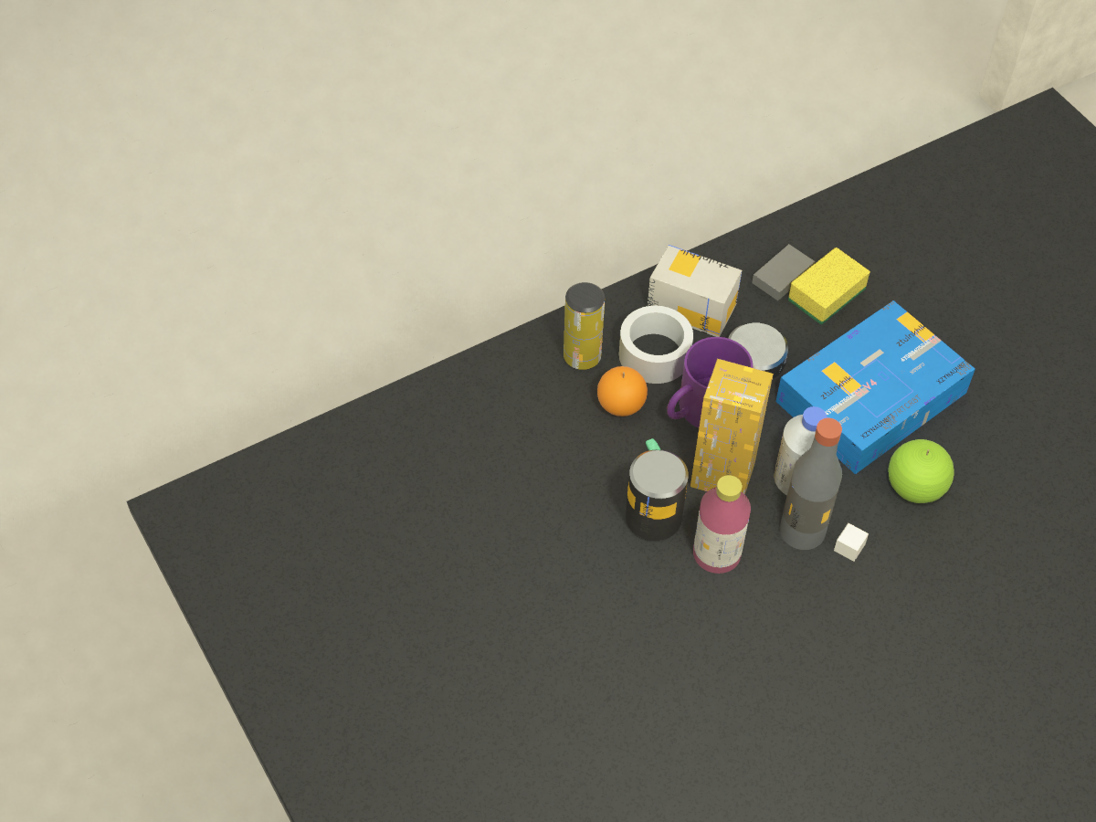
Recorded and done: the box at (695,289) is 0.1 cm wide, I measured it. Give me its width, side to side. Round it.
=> That 0.1 cm doesn't fit this picture. I'd estimate 0.1 m.
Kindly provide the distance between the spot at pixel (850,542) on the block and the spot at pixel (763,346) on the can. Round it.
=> Approx. 0.3 m.
